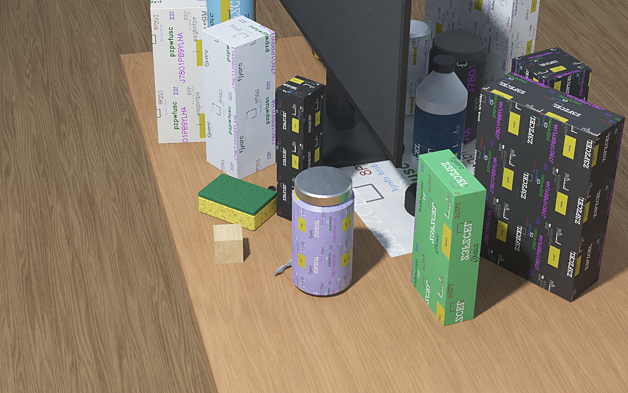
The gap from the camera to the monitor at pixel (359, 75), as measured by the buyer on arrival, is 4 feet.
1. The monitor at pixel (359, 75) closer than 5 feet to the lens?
Yep.
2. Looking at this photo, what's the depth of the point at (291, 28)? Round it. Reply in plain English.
9 feet from the camera.
